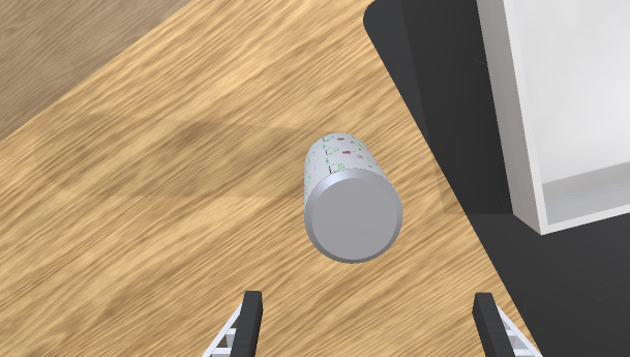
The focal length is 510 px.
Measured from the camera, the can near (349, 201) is 0.263 metres away.
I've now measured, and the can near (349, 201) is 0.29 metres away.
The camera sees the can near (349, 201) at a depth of 0.29 metres.
